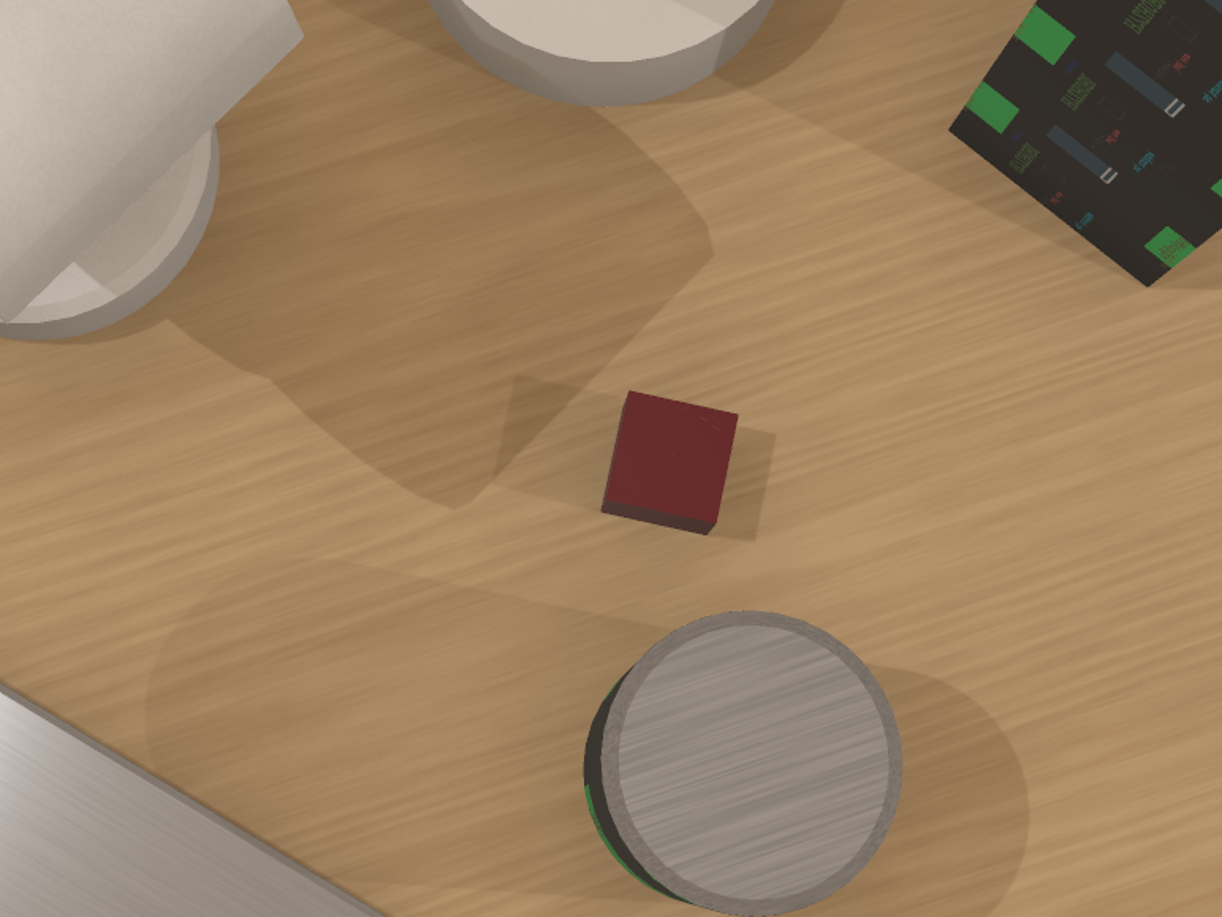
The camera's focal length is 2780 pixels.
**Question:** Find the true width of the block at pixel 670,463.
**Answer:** It measures about 0.032 metres.

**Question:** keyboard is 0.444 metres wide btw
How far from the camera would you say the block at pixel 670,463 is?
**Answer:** About 0.77 metres.

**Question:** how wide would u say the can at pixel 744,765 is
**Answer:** About 0.076 metres.

